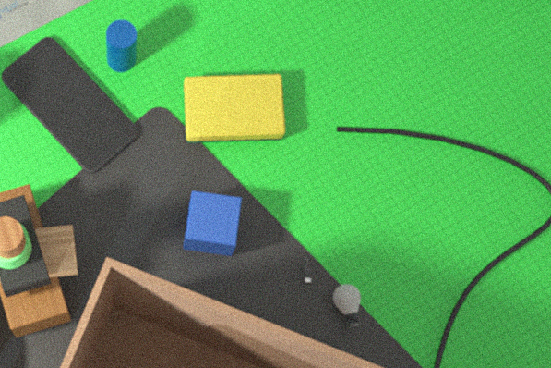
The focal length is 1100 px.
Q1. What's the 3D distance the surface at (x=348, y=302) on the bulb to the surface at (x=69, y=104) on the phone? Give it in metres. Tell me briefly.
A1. approx 0.374 m

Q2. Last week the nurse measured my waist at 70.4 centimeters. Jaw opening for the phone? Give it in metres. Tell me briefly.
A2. roughly 0.076 m

